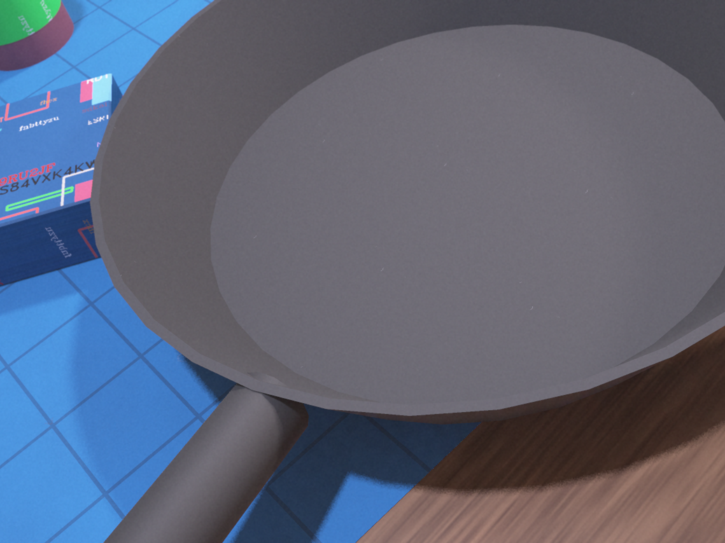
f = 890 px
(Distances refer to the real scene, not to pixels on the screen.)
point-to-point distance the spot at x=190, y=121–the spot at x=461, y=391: 15.4 cm
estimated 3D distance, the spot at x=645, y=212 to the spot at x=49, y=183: 21 cm
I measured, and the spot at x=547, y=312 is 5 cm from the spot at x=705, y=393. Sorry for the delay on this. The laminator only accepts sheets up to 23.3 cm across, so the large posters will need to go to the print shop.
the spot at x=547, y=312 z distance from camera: 26.9 cm
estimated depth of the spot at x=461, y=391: 25.7 cm
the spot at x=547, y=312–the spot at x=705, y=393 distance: 5 cm
